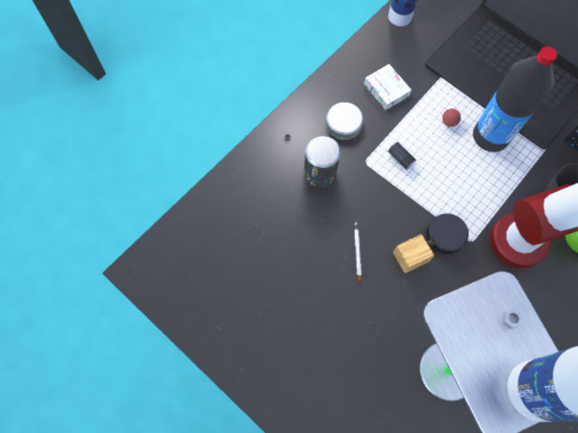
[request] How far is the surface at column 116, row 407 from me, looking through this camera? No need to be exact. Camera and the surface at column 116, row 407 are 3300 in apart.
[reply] I think there's been a mix-up: it looks like 75 in, not 3300 in.
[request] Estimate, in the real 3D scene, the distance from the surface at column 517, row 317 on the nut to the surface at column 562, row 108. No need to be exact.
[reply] 27 in
